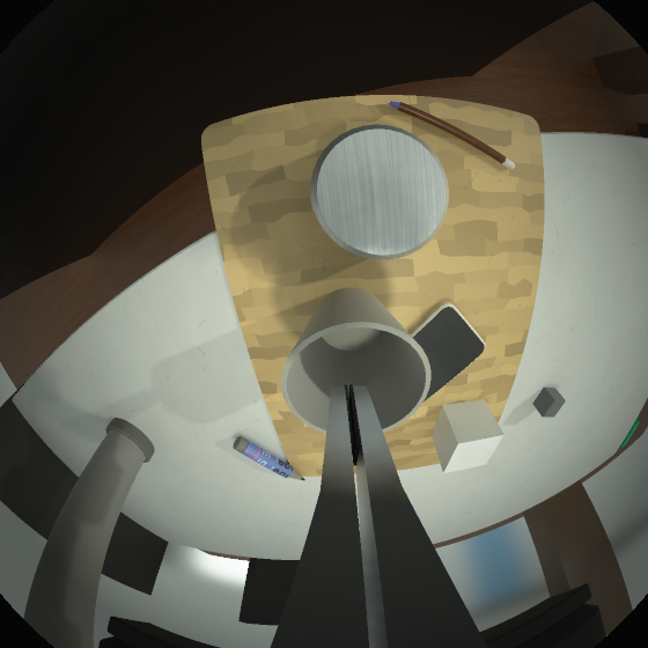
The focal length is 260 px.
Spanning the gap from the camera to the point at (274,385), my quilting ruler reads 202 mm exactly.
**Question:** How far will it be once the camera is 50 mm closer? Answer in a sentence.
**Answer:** That comes to 152 mm.

